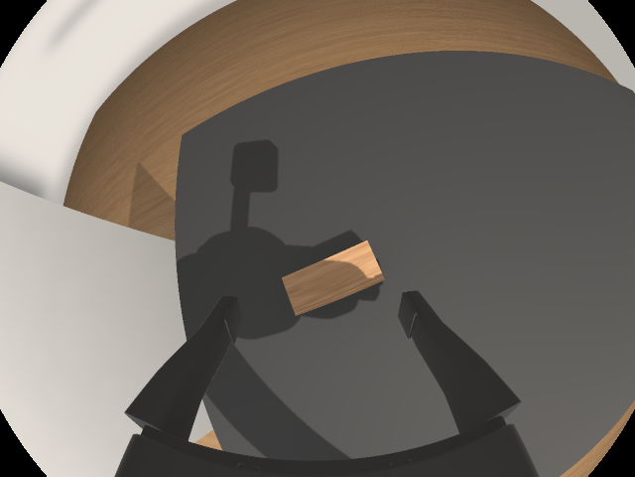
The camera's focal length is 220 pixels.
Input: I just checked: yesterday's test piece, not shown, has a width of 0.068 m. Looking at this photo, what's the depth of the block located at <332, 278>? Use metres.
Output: Roughly 0.136 m
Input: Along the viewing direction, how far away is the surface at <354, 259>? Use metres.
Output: Roughly 0.135 m
